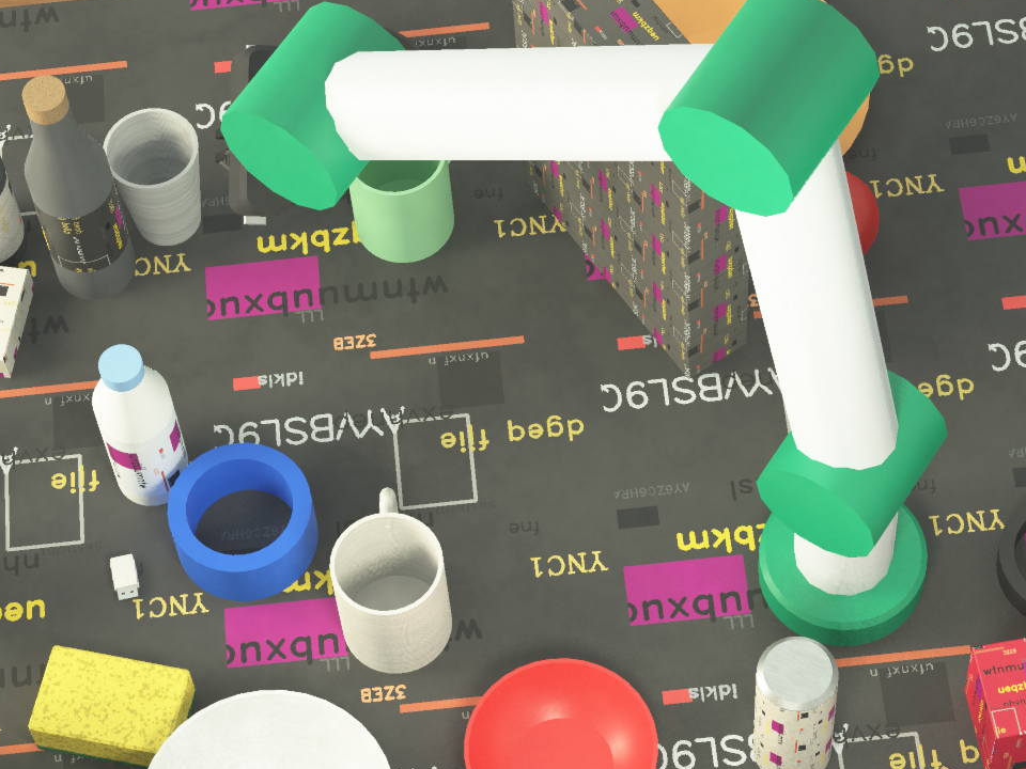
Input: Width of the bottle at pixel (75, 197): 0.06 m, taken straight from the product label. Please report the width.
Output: 0.06 m.
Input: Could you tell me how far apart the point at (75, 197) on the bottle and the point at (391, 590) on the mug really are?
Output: Approximately 0.37 m.
